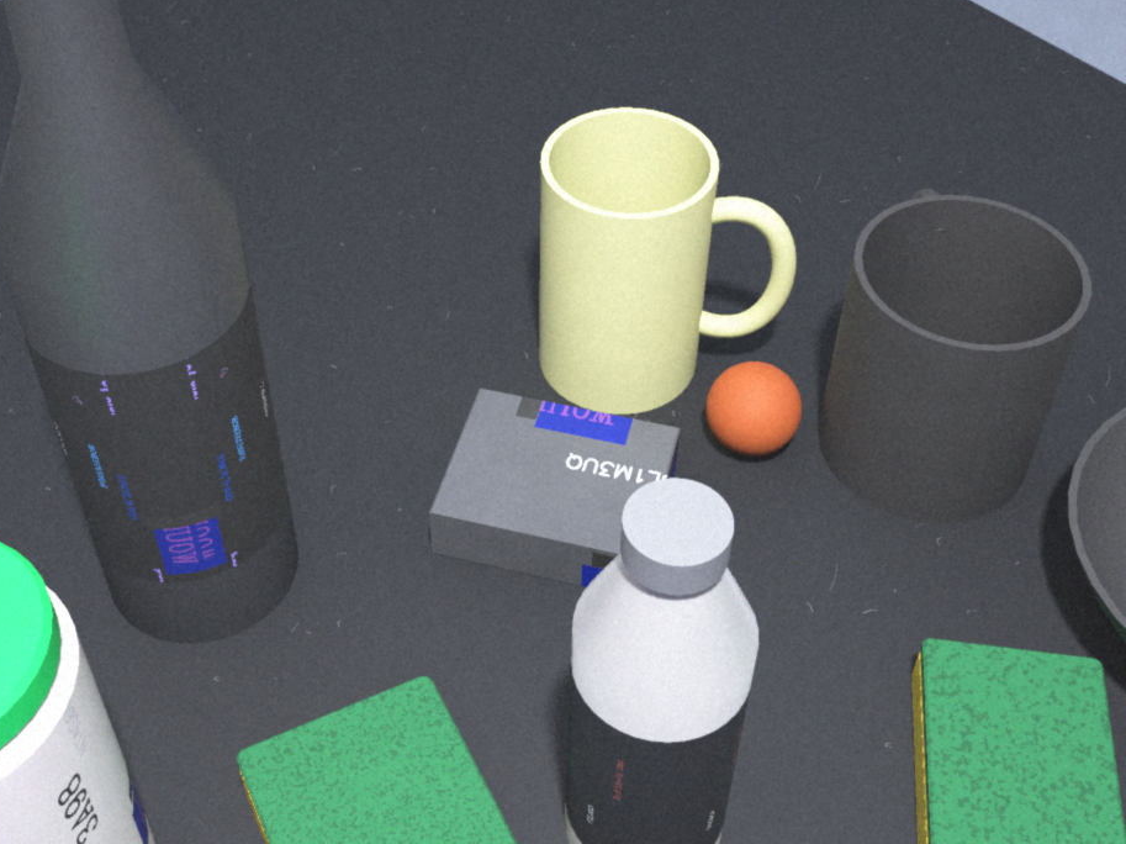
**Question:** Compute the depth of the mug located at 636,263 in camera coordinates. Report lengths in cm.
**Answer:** 59.7 cm.

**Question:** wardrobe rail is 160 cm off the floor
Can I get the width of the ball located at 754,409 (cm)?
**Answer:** 3.9 cm.

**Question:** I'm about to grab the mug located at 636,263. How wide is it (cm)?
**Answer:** 10.5 cm.

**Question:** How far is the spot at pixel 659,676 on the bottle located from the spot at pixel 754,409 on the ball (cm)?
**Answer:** 21.6 cm.

